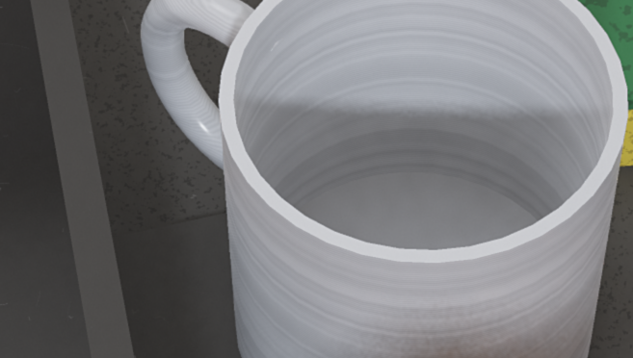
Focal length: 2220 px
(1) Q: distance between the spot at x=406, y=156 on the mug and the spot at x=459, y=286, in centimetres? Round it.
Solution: 10 centimeters.
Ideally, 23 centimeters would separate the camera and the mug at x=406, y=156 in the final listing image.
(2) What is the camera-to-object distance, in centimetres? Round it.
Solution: 54 centimeters.
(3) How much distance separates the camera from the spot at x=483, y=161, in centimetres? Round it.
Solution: 53 centimeters.
